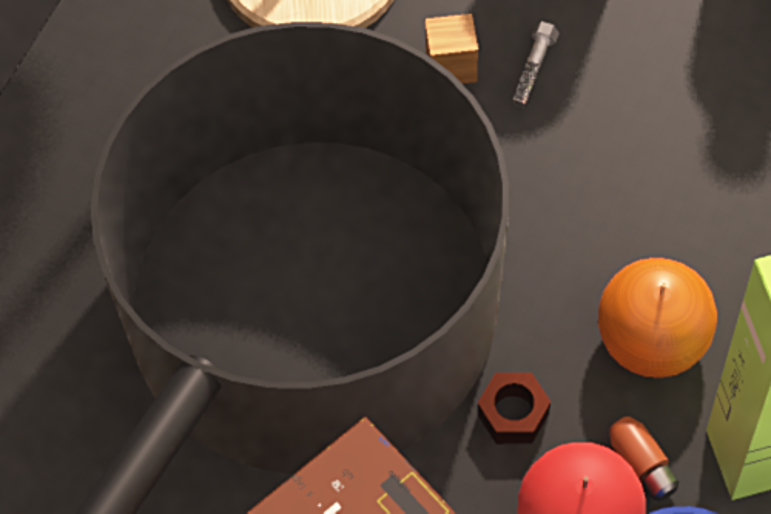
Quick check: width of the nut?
roughly 3.6 cm
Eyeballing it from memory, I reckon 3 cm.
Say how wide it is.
The nut: about 3.6 cm.
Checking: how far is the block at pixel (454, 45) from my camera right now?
The block at pixel (454, 45) sits about 113.8 cm away.
